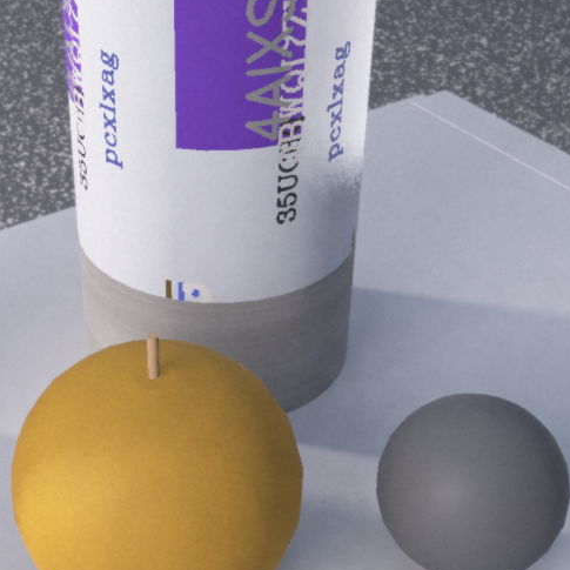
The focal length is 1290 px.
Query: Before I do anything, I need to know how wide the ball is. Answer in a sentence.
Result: I'd estimate 4 cm.
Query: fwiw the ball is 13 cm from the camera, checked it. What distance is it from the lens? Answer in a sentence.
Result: It's 13 cm.
